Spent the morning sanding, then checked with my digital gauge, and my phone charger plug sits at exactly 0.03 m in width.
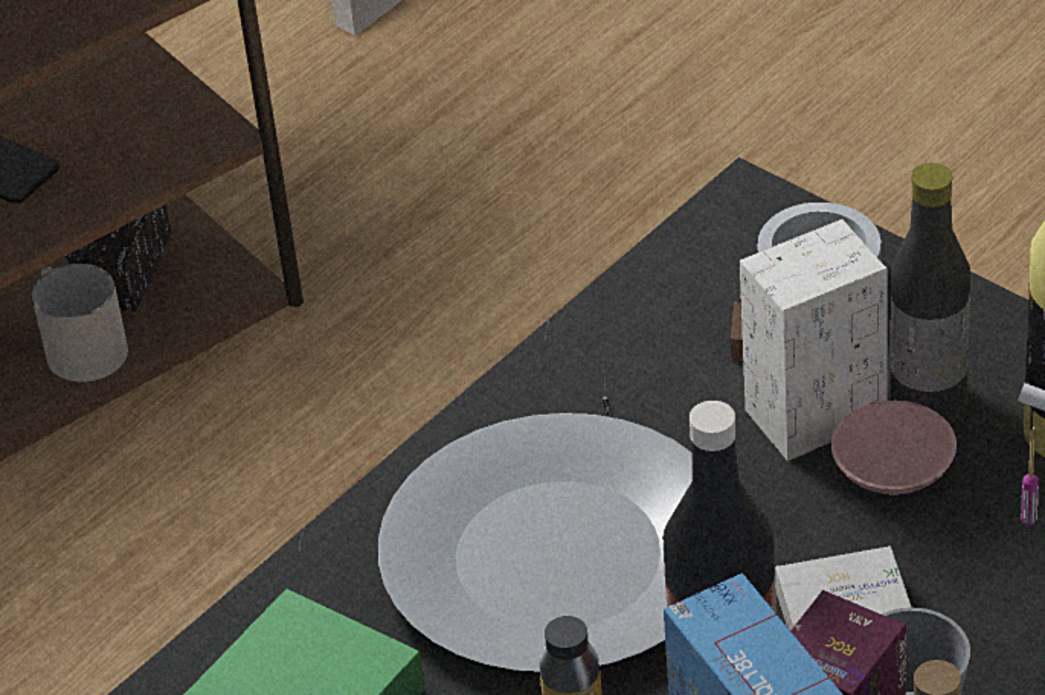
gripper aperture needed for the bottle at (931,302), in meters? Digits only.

0.06

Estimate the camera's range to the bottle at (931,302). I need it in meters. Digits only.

2.68

